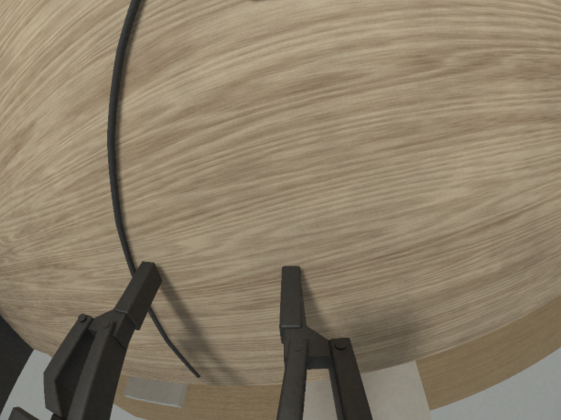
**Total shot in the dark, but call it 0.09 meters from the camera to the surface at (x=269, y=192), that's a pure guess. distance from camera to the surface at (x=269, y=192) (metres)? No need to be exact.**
The surface at (x=269, y=192) sits 0.11 meters from the camera.

